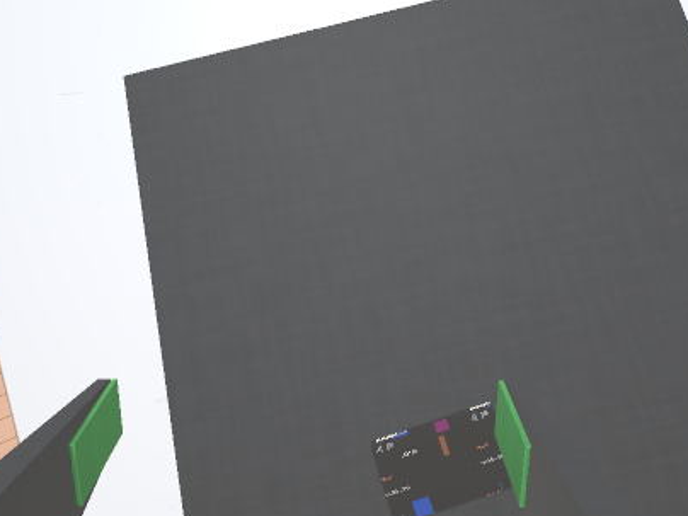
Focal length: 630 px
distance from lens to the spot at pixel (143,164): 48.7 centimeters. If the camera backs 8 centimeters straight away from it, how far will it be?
56.7 centimeters
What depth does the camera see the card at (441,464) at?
around 43.1 centimeters
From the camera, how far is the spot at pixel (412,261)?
around 45.4 centimeters
